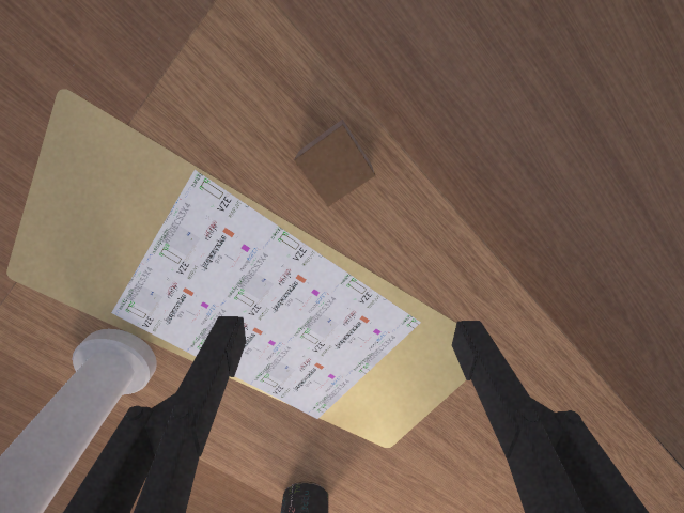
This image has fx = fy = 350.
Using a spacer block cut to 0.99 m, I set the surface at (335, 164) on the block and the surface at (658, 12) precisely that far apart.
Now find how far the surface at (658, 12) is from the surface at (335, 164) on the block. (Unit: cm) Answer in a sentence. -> Taking depth into account, the surface at (335, 164) on the block and the surface at (658, 12) are 99cm apart.
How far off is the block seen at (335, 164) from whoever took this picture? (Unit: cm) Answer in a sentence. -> Relative to the camera, the block seen at (335, 164) sits at a depth of 28.8cm.
